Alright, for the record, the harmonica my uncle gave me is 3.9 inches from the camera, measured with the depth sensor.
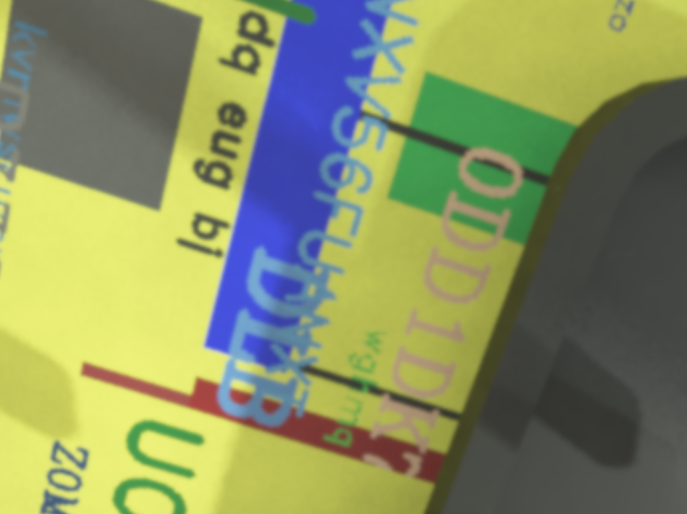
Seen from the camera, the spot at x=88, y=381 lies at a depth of 5.5 inches.
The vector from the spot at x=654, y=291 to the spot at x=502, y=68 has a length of 1.8 inches.
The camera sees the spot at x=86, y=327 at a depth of 5.4 inches.
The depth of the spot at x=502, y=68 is 4.4 inches.
